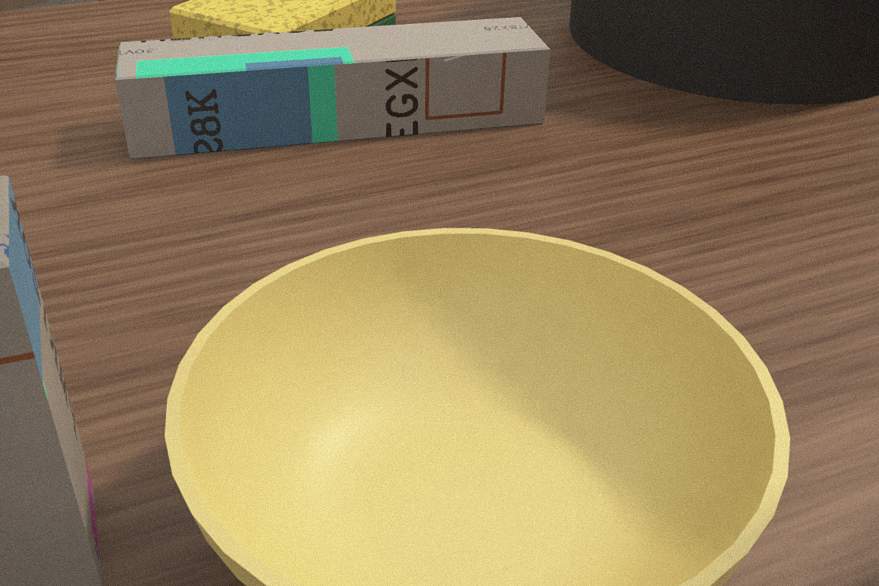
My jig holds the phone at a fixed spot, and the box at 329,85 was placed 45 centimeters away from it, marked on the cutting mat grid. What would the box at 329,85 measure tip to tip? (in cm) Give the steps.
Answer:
Distance = 45.0 cm (from the question)
Opposite edges: (119, 101), (547, 74)
Size in pixels = √((547 − 119)² + (101 − 74)²) = 429 px
Focal length ≈ 950 px
Actual size = distance × size in pixels / focal length = 45.0 × 429 / 950 = 20.3 cm
